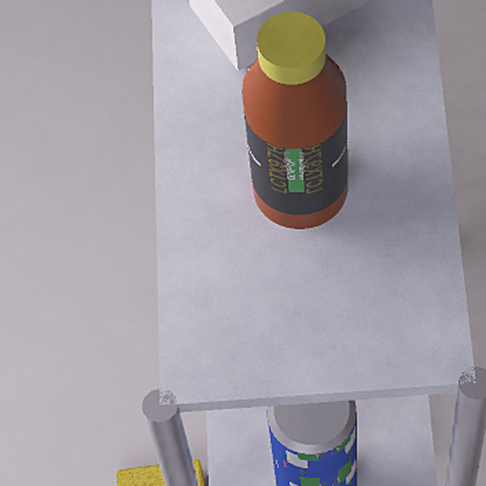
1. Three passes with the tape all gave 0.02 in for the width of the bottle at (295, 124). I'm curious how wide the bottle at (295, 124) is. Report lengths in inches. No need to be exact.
That 0.02 in doesn't fit this picture. I'd estimate 2 in.
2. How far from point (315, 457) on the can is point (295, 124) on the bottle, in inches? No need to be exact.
around 12 in
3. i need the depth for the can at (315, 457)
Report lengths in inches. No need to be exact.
around 39 in
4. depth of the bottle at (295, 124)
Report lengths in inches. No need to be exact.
around 30 in
